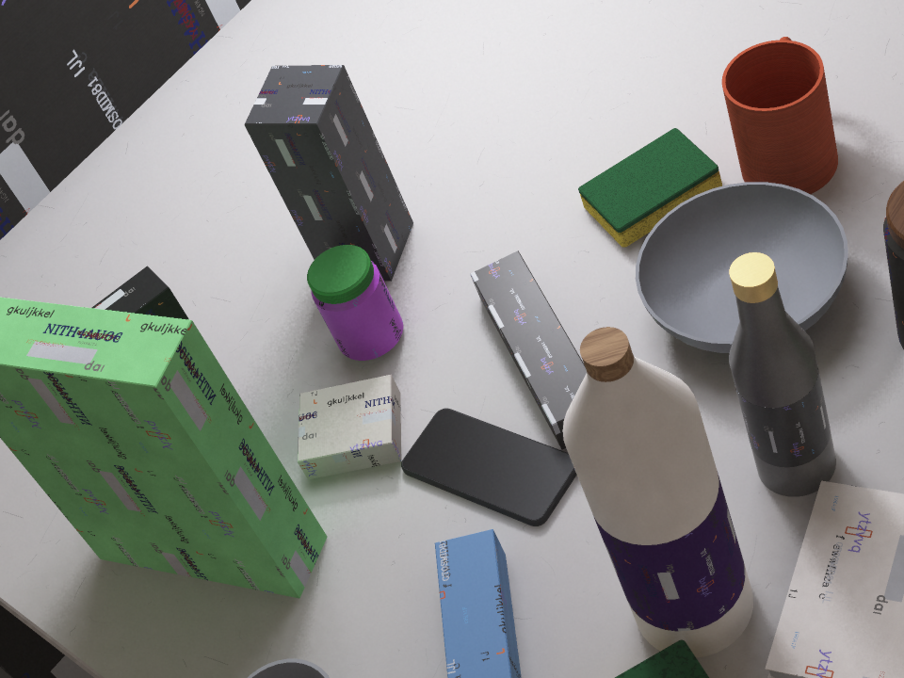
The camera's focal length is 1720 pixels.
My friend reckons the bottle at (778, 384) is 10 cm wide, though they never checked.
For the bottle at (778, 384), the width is 6 cm.
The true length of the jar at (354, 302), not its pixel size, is 10 cm.
